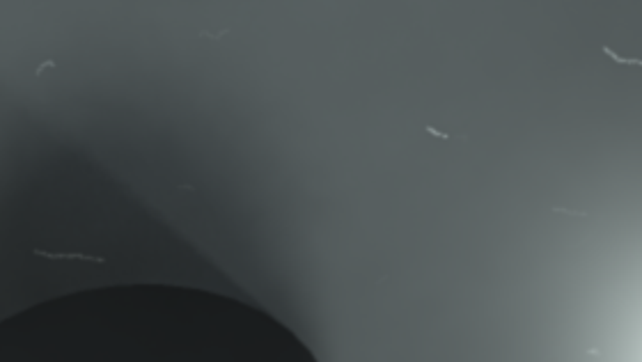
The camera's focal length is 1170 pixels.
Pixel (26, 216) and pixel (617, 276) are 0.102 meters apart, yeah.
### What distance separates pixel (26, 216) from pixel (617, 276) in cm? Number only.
10.2

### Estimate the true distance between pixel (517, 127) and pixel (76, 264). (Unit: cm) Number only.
7.2

